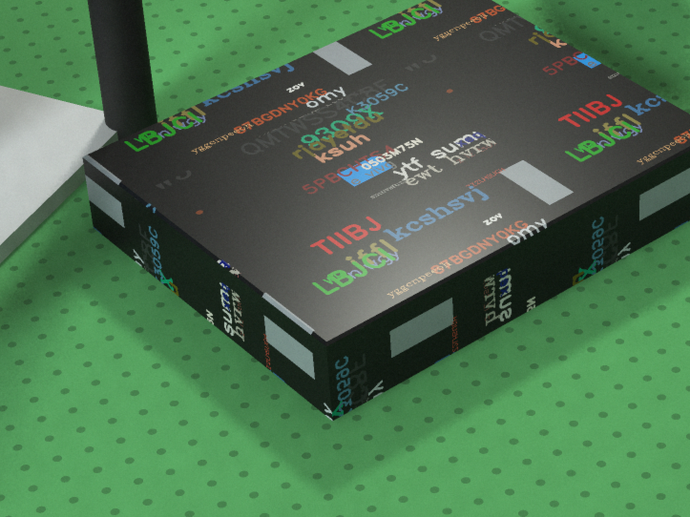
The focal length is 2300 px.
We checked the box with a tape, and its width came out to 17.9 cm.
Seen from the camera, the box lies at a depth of 78.4 cm.
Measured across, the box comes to 17.9 cm.
